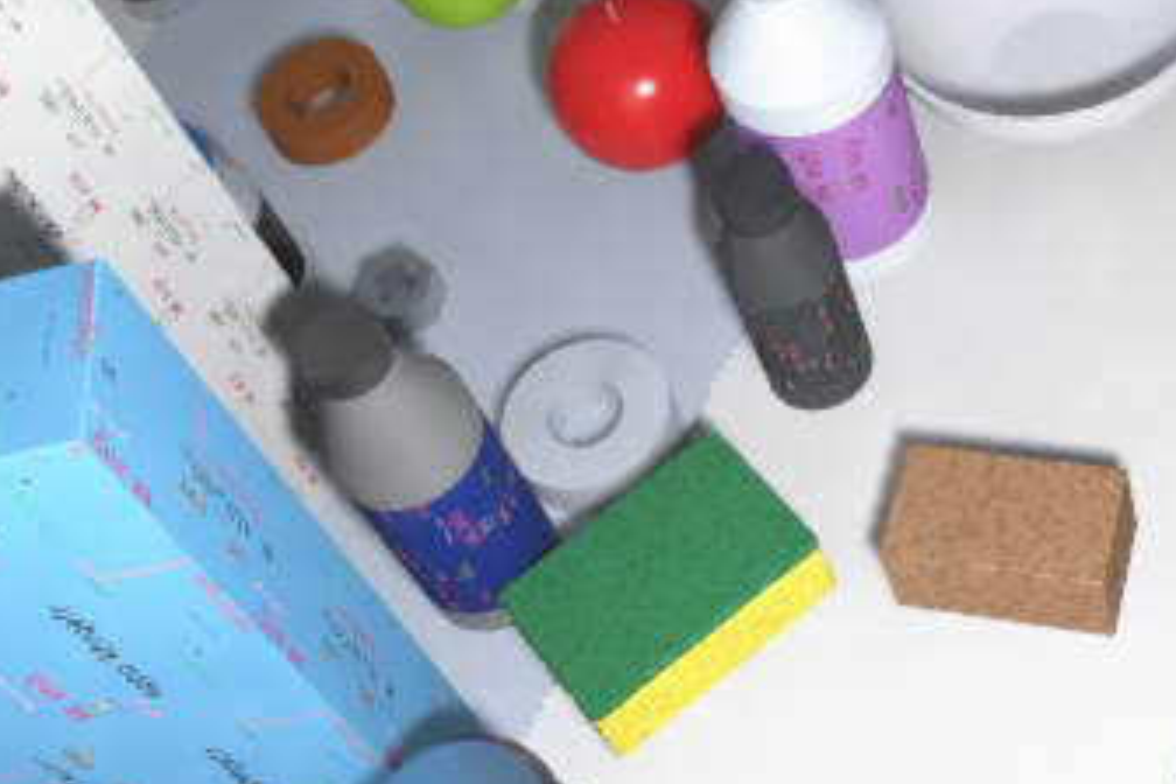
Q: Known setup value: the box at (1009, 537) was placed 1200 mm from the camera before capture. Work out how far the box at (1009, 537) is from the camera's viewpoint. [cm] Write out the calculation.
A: Distance = 120.0 cm (your figure)
So the depth is 120.0 cm.
